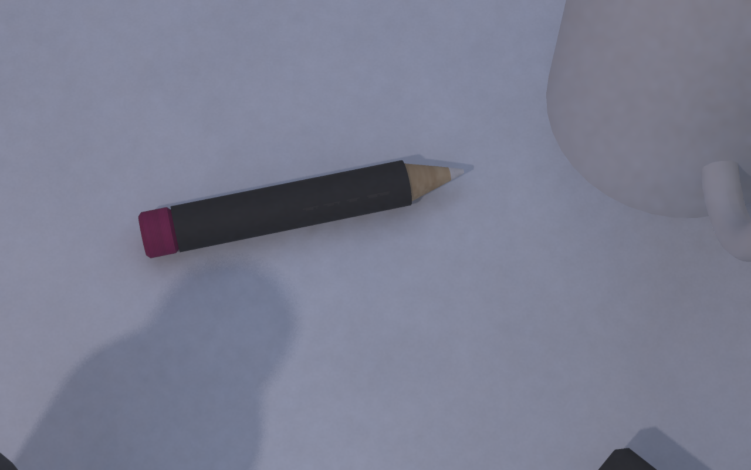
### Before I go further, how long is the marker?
9.1 cm.

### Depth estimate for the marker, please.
38.5 cm.

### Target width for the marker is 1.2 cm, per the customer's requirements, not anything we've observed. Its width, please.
1.3 cm.

